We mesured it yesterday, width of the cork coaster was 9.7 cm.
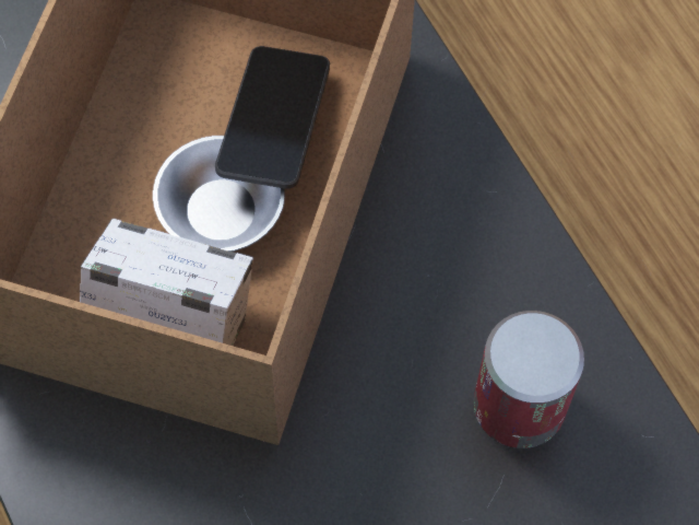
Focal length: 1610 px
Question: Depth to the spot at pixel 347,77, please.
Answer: 141.7 cm

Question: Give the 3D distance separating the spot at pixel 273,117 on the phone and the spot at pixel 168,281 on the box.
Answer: 19.5 cm

